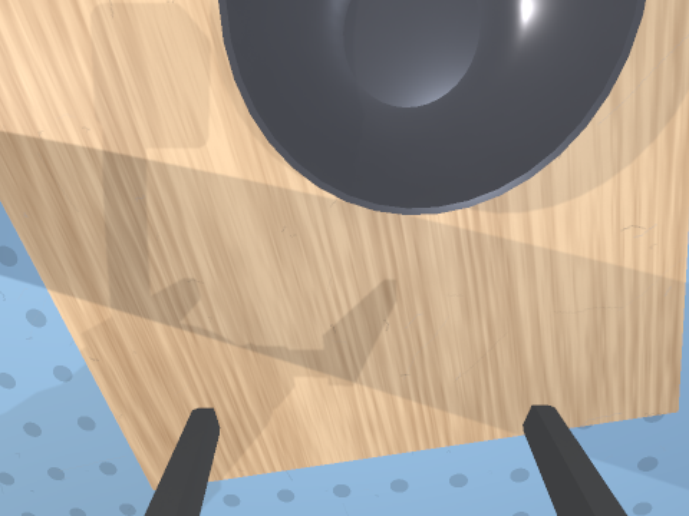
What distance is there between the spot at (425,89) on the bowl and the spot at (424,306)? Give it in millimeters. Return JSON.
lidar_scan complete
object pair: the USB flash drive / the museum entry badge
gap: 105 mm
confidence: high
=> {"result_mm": 121}
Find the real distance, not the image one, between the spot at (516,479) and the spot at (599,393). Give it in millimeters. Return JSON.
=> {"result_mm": 87}
